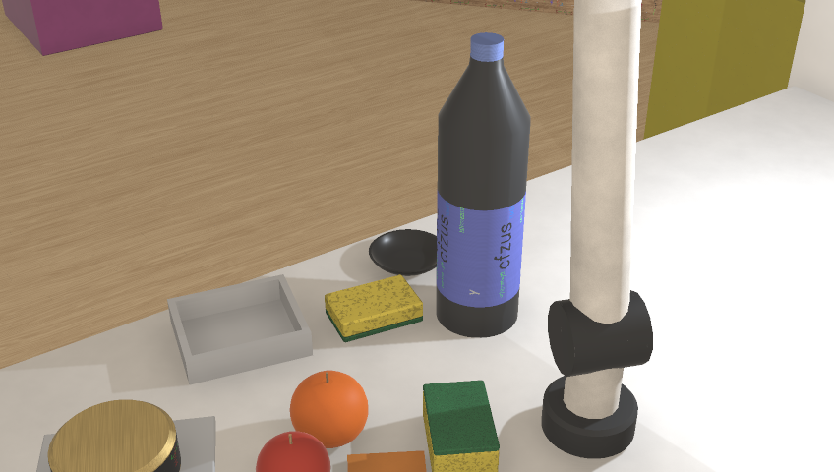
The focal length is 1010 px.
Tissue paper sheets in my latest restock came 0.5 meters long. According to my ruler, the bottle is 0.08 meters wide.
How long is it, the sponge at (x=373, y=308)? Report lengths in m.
roughly 0.09 meters
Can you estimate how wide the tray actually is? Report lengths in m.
roughly 0.12 meters
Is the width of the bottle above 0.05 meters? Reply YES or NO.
YES
